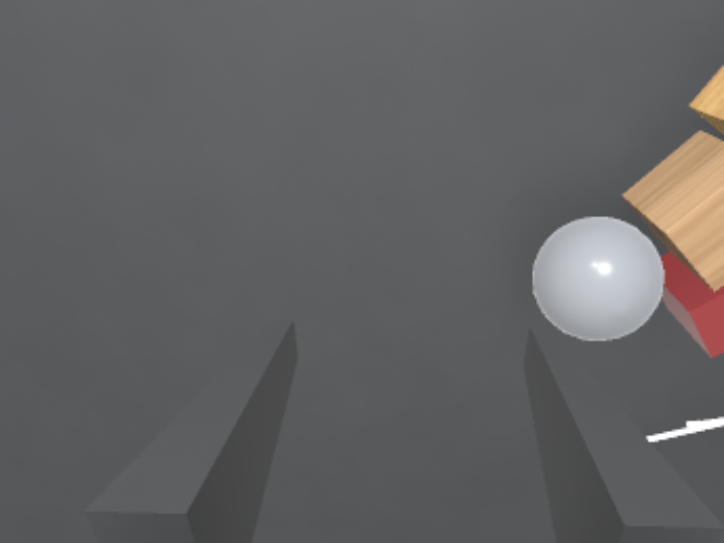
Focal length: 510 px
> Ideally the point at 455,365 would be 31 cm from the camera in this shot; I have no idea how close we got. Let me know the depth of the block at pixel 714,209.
22.6 cm
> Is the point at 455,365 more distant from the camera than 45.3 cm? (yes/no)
no
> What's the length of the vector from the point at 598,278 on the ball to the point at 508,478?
22.7 cm
